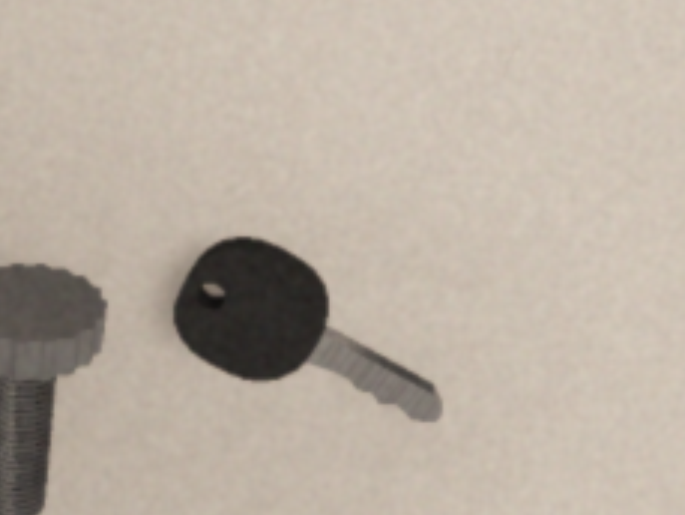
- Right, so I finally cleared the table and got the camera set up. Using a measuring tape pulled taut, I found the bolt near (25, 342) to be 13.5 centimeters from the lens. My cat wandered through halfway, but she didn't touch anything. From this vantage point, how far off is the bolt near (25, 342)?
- It's 13.5 centimeters away.
